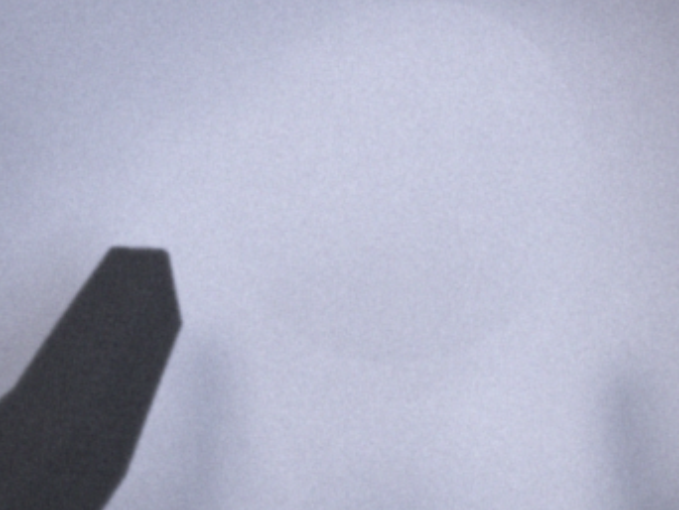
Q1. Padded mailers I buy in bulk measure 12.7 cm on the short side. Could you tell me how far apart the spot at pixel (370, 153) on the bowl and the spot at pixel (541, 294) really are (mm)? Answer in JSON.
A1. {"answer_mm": 54}

